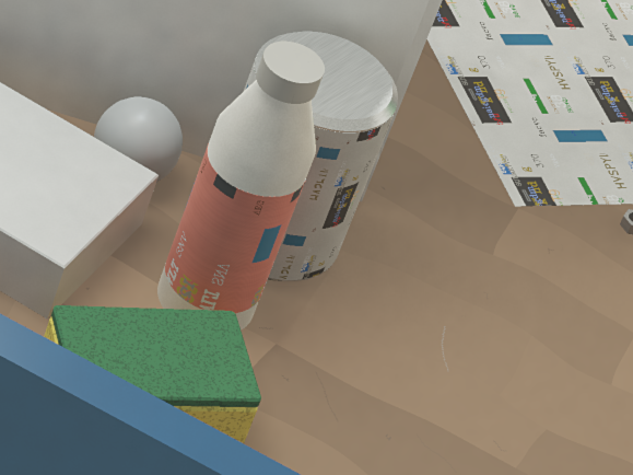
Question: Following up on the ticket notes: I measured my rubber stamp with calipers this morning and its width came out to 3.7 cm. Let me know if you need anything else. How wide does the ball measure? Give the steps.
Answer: Depth ≈ 161.9 cm
Edge pixels: (109, 107), (179, 156)
Size in the image = √((179 − 109)² + (156 − 107)²) = 85 px
Focal length ≈ 3190 px
Physical size = depth × size in the image ÷ focal length = 161.9 × 85 ÷ 3190 = 4.3 cm
